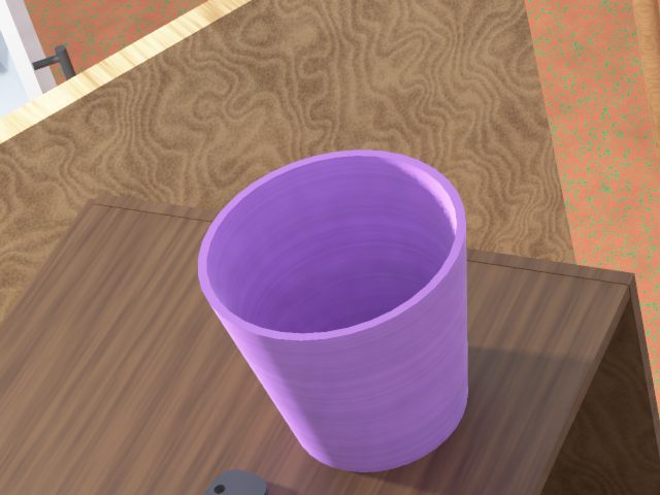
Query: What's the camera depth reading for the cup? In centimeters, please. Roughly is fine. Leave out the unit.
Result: 74
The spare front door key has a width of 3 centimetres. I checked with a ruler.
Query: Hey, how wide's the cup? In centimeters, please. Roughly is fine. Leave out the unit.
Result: 8
